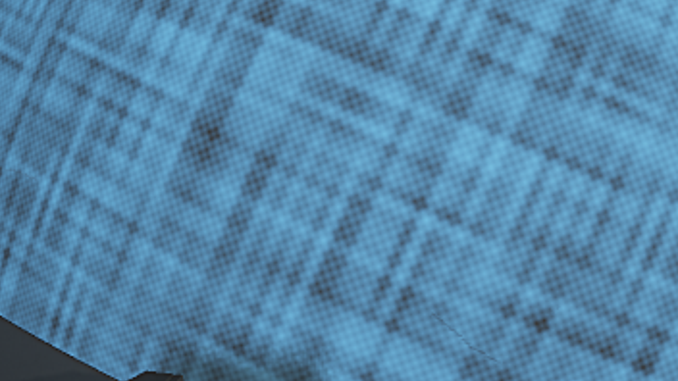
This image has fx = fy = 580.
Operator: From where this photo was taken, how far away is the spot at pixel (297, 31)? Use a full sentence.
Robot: The scene depth at the spot at pixel (297, 31) is 12.4 cm.
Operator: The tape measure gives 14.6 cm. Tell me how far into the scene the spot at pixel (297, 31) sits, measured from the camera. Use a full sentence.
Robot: The distance between the lens and the spot at pixel (297, 31) is 14.6 cm.
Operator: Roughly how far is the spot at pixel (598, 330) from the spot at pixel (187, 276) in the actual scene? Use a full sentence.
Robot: A straight line from the spot at pixel (598, 330) to the spot at pixel (187, 276) would be 10.3 cm long.
